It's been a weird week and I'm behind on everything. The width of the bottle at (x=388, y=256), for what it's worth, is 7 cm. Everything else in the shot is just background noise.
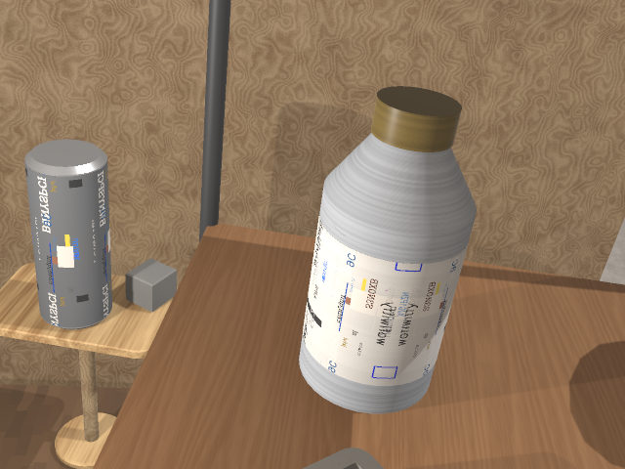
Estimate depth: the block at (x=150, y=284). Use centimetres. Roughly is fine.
67 cm

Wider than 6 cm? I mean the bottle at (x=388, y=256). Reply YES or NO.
YES

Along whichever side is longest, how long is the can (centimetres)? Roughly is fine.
18 cm

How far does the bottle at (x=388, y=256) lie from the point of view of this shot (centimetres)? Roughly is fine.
30 cm

